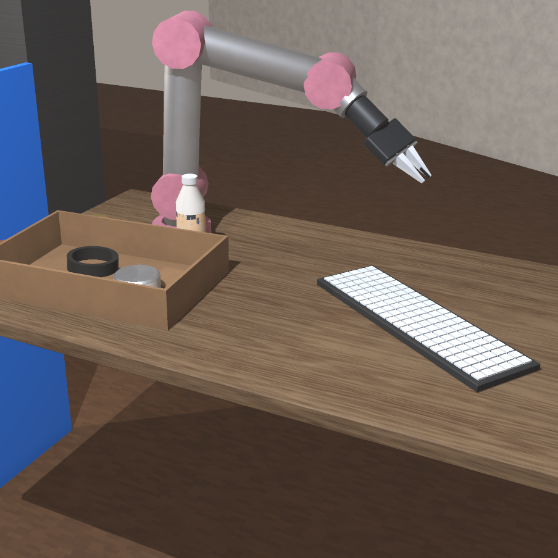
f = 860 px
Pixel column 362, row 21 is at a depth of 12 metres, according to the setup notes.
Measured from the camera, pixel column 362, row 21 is 12 metres away.
